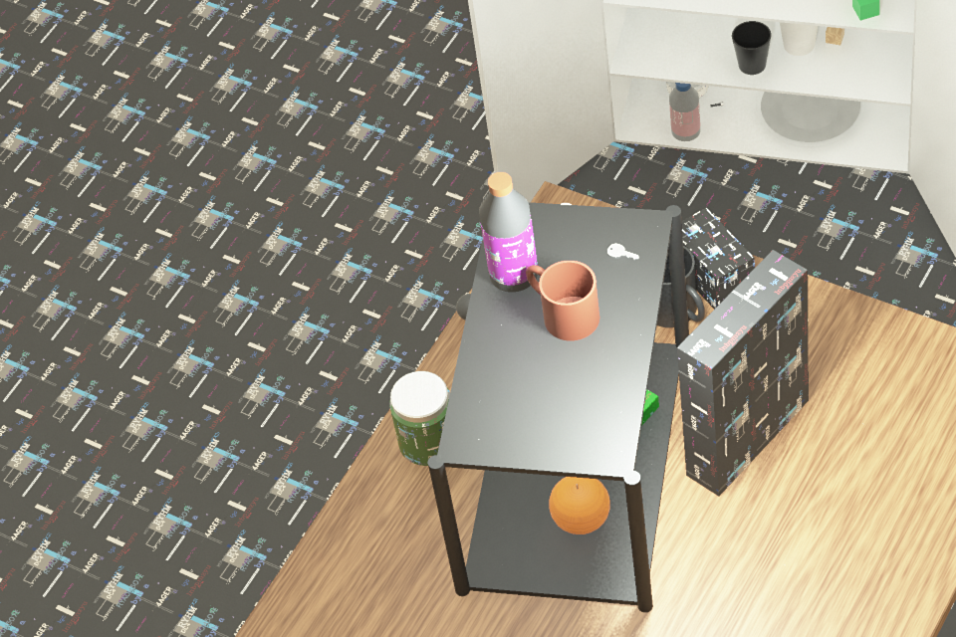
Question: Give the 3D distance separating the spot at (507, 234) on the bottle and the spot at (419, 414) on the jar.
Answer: roughly 0.35 m

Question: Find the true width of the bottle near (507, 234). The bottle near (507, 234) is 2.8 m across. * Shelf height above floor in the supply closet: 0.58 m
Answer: About 0.06 m, going by the photo. Is 2.8 m a typo?

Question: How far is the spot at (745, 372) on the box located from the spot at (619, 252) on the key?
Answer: roughly 0.23 m

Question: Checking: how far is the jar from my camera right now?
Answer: roughly 3.49 m

